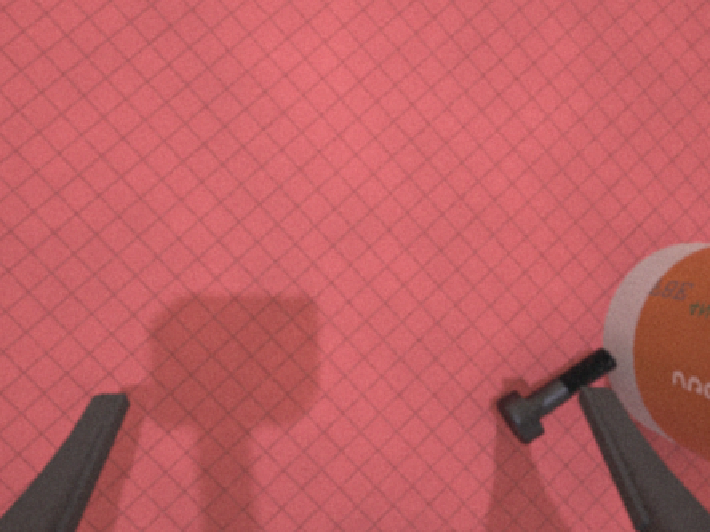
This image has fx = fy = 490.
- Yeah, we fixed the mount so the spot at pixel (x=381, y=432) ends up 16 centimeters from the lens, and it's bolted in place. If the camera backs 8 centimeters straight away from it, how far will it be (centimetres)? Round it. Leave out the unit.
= 24
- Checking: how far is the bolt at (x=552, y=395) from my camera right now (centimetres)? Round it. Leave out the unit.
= 15
